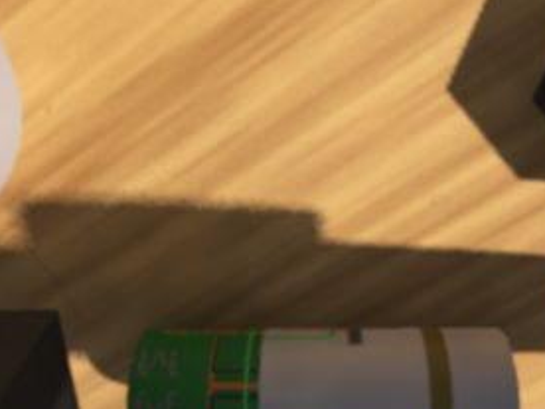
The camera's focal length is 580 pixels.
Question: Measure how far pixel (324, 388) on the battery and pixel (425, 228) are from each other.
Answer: Approximately 35 mm.

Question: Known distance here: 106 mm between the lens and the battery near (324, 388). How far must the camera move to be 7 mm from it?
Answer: 99 mm.

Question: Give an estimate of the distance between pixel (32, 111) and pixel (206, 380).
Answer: Approximately 58 mm.

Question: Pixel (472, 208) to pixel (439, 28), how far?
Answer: Approximately 35 mm.

